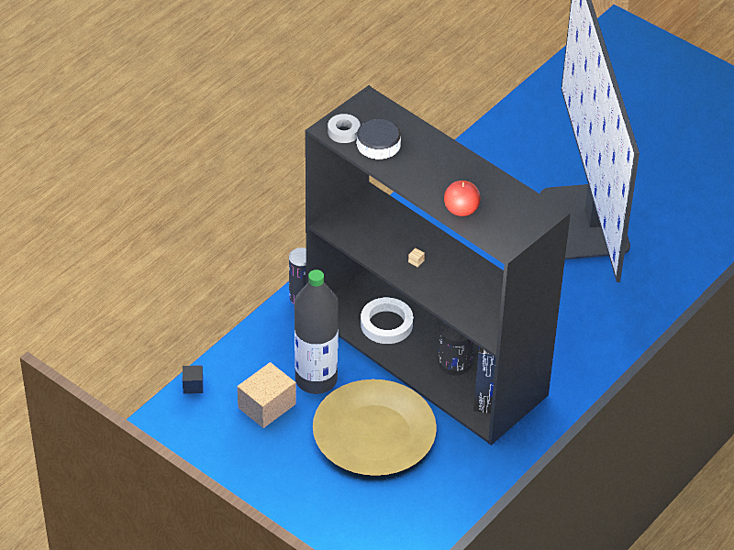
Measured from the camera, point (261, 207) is 5.69 m away.
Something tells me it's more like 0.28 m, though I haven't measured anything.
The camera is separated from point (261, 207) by 5.69 m.
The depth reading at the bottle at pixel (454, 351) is 4.45 m.
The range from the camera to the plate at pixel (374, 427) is 4.41 m.
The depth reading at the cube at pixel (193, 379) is 4.44 m.
